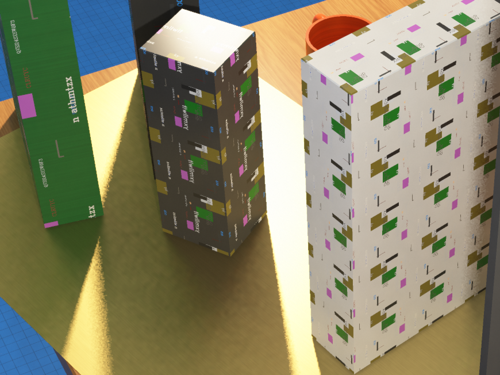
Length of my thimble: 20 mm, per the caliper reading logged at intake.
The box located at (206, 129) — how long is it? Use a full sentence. The overall length of the box located at (206, 129) works out to 217 mm.
